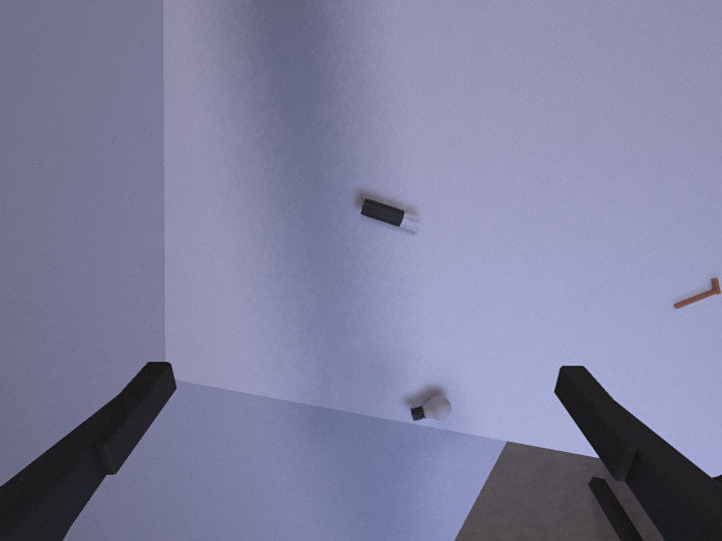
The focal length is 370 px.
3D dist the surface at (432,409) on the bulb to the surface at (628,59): 333 mm
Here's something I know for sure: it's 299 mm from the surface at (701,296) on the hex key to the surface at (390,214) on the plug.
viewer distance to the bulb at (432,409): 381 mm
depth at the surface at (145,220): 334 mm
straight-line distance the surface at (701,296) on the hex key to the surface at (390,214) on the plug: 299 mm
